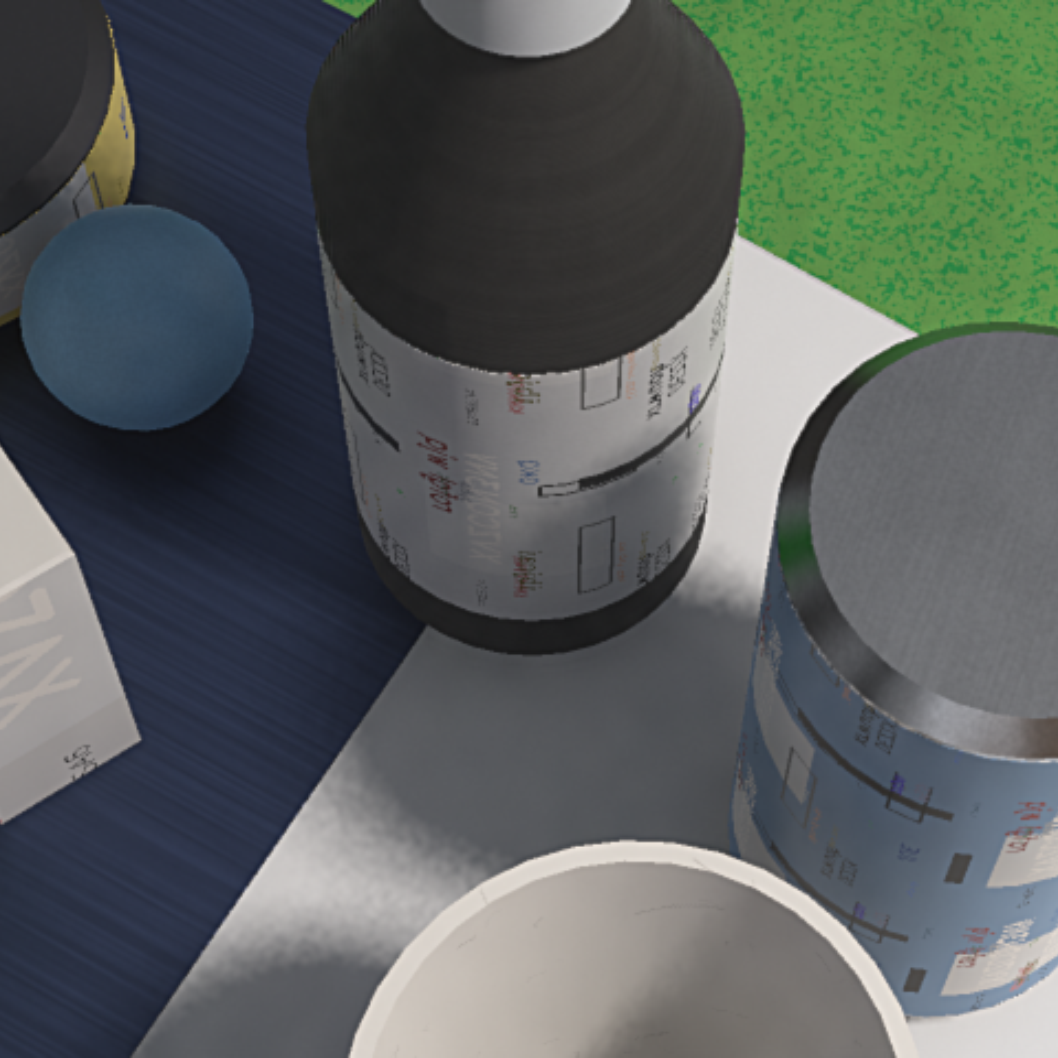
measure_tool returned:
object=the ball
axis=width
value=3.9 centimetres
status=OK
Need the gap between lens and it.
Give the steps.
True span = 3.9 cm (from the question)
Edge pixels: (20, 317), (252, 317)
Apparent span = 252 - 20 = 232 px
Focal length ~ 2680 px
Depth = focal length * true span / apparent span = 2680 * 3.9 / 232 = 45.1 cm
